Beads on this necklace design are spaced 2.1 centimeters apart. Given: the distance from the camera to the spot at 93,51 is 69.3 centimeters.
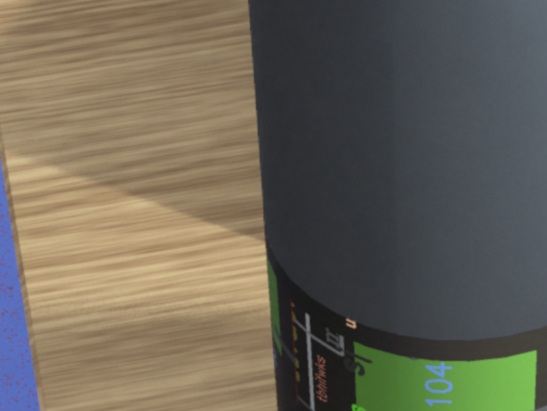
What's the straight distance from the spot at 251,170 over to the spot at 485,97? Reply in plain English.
It comes to 28.9 centimeters.
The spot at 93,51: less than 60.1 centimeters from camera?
no
